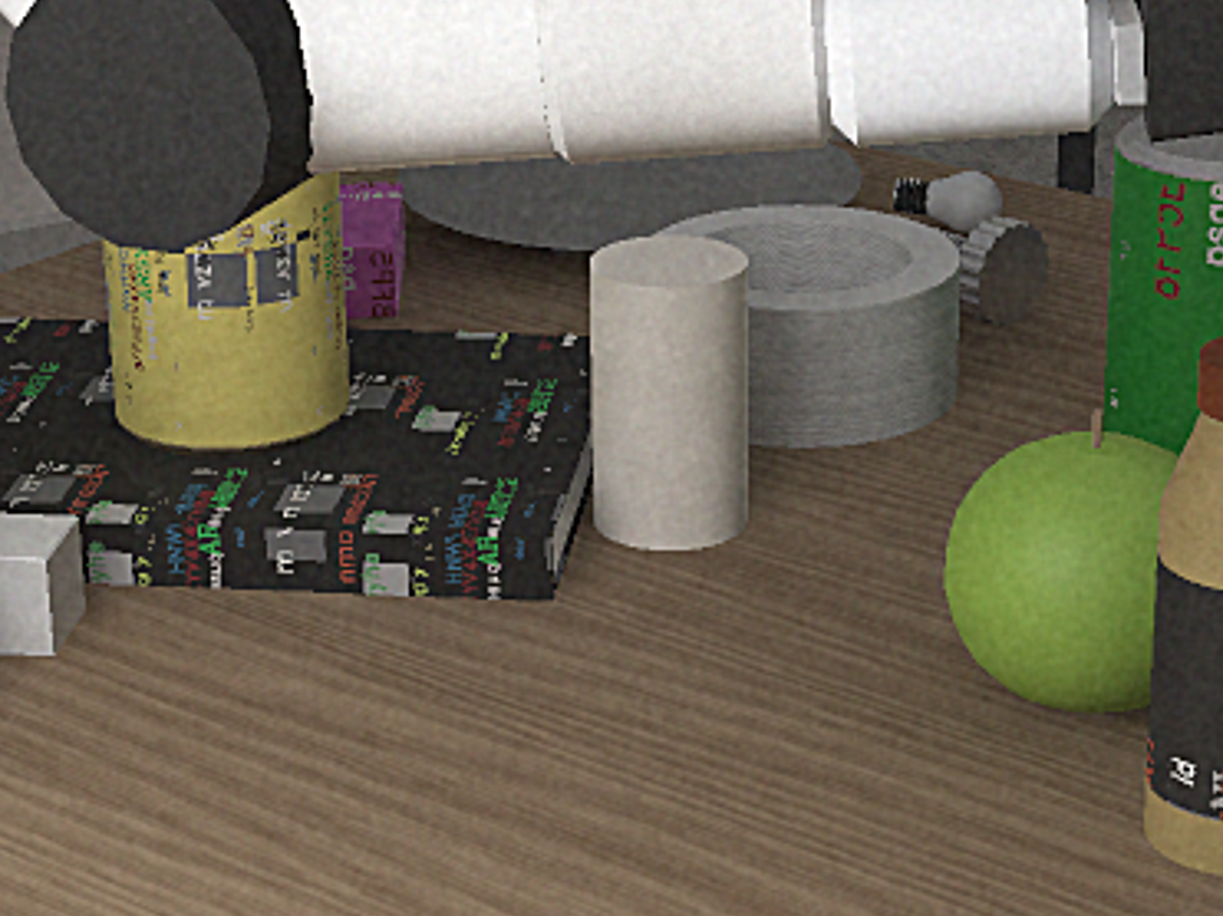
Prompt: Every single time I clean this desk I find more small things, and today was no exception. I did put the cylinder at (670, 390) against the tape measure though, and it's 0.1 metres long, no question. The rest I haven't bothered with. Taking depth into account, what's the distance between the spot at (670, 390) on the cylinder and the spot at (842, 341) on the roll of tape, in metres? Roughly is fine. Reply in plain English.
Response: I get 0.11 metres.

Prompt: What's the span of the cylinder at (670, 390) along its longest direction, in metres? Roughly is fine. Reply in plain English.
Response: The stated value is 0.1 metres.

